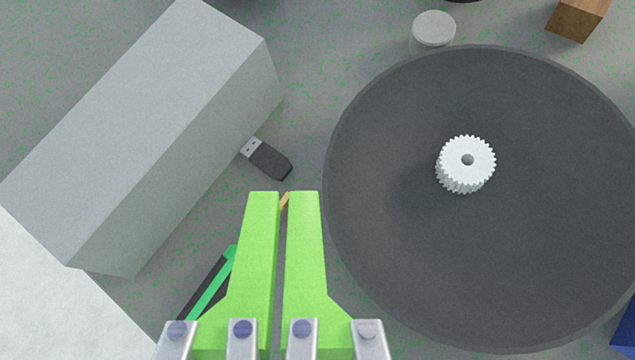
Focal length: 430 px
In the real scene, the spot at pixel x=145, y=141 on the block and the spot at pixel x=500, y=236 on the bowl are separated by 20.9 cm, point to point.
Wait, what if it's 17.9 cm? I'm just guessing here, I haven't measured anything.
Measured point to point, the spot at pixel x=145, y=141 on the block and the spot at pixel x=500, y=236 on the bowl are 20.9 cm apart.
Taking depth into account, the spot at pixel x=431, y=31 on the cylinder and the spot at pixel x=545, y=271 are 16.2 cm apart.
